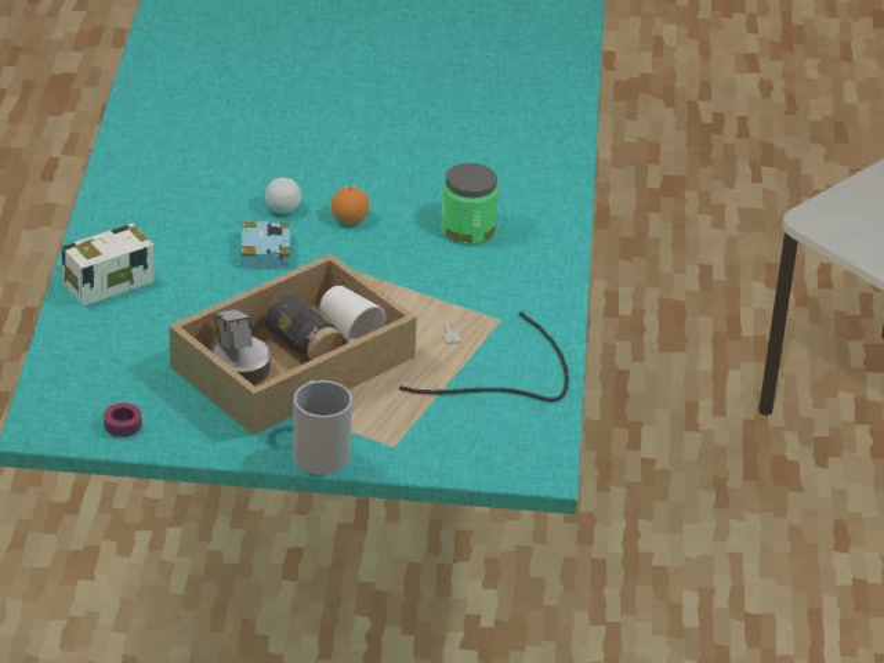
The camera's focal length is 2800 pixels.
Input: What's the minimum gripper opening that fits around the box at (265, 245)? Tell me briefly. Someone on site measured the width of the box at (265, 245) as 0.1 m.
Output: It's 0.1 m, as stated.
